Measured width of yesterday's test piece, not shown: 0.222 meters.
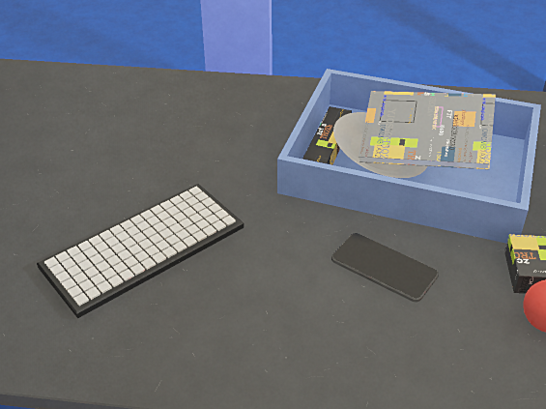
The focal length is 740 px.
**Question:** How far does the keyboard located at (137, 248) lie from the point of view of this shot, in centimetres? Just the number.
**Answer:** 114.9

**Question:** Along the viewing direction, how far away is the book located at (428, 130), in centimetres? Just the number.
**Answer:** 125.4

